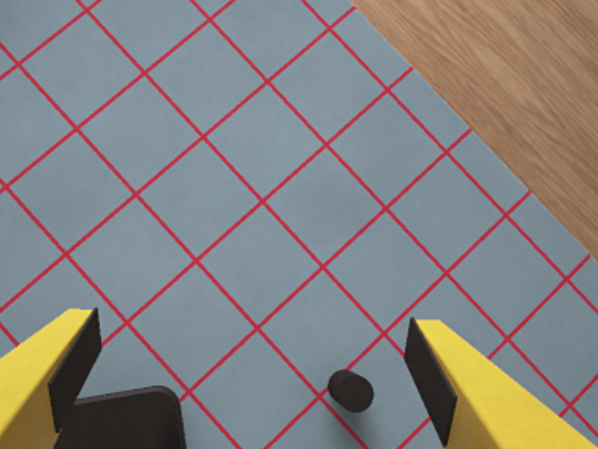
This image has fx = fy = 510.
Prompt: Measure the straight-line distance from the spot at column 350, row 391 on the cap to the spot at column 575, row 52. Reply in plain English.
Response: Roughly 1210 millimeters in a straight line.

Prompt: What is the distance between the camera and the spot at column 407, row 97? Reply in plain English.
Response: Maybe 270 millimeters.

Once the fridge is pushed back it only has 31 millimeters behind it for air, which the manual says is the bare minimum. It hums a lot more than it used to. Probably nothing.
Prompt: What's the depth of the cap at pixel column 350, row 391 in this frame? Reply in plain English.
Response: I'd say 221 millimeters.

